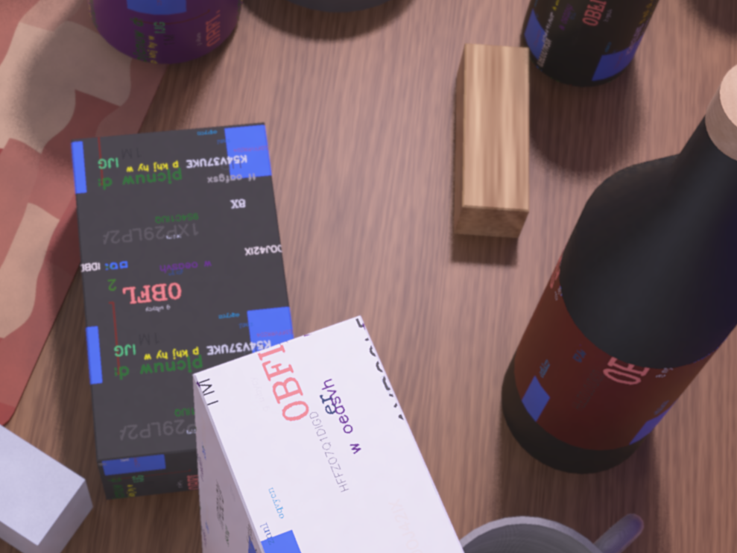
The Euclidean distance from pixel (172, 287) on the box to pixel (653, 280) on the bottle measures 23.8 cm.
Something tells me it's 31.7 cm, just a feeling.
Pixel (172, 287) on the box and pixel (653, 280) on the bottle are 23.8 cm apart.
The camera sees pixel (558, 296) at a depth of 65.2 cm.
